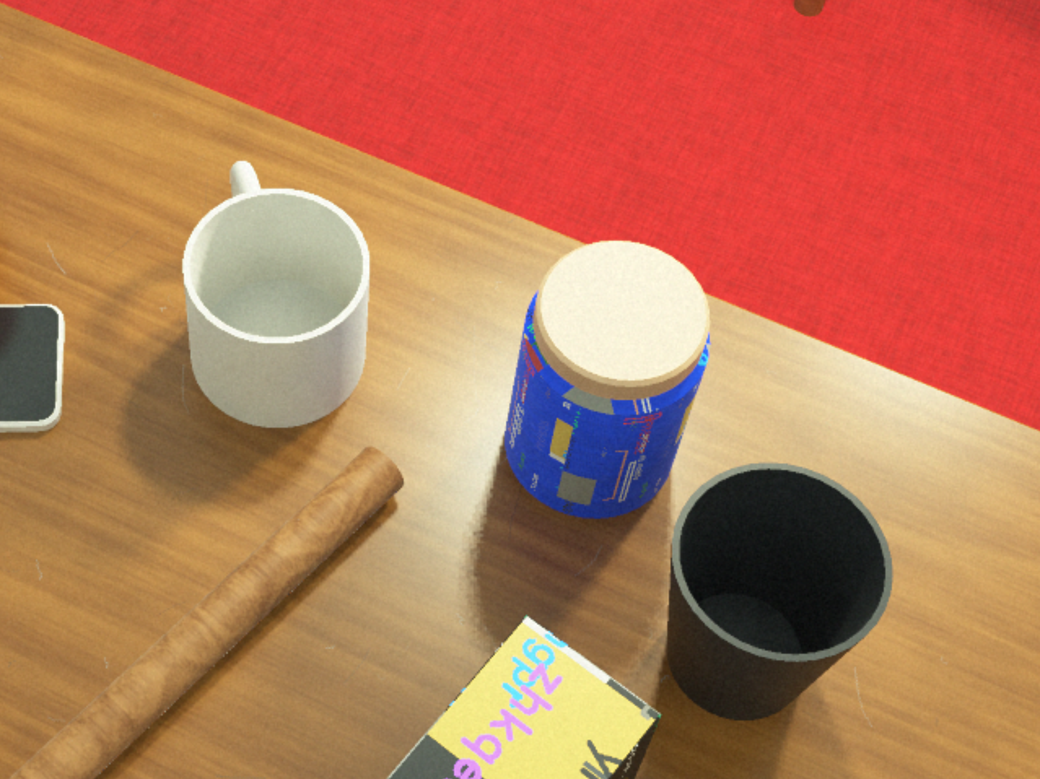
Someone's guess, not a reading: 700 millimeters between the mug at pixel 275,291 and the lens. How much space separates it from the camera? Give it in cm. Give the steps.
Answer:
Physical span ≈ 8.6 cm
Endpoints: (186, 294), (367, 294)
Span in pixels = 367 − 186 = 181 px
Focal length ≈ 2000 px
Distance from the camera = focal length × physical span / span in pixels = 2000 × 8.6 / 181 = 95.0 cm
